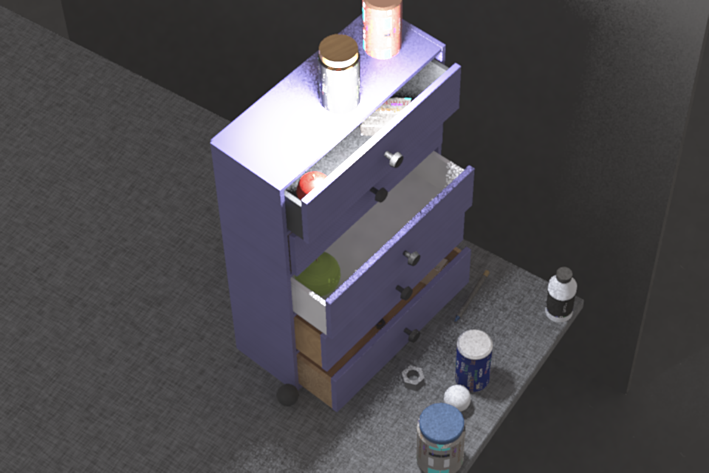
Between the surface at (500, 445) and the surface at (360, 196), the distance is 4.6 ft.
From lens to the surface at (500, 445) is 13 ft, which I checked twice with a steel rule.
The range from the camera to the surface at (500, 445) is 13 ft.
